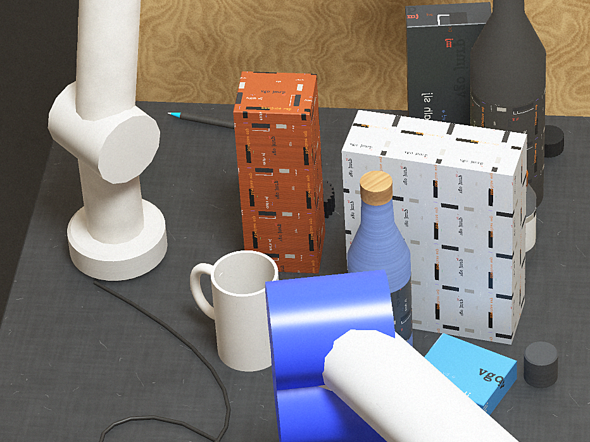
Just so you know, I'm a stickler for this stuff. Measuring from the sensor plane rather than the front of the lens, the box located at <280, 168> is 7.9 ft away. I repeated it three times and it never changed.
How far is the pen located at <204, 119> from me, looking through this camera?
around 8.7 ft

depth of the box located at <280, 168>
7.9 ft

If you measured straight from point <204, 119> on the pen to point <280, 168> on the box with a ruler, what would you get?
around 0.9 ft

